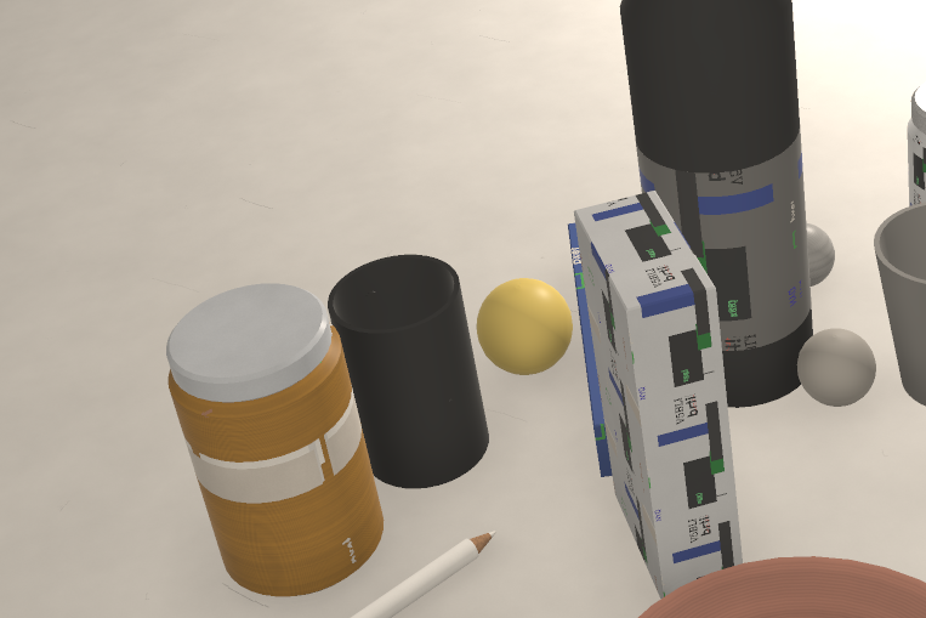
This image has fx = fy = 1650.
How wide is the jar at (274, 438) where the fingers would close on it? Roughly 84mm
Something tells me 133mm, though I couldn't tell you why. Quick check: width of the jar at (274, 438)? Roughly 84mm
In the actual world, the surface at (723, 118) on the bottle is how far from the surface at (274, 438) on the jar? Roughly 272mm
